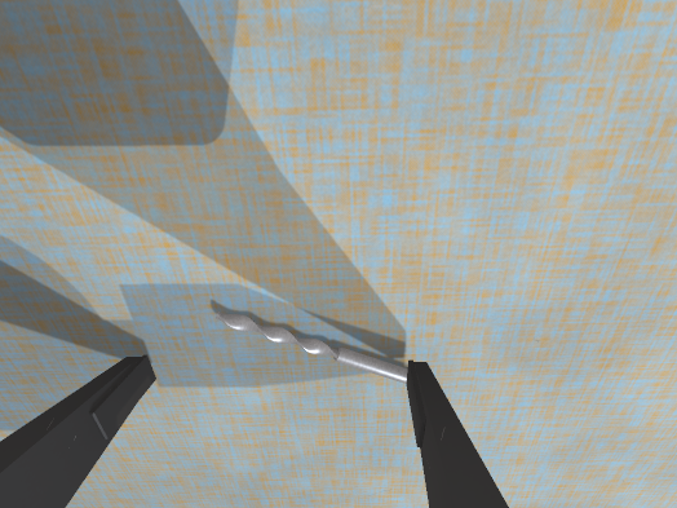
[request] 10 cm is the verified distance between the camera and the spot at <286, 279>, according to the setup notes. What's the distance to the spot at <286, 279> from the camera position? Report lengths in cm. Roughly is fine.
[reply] 10 cm.
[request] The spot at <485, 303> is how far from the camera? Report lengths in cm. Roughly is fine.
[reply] About 10 cm.
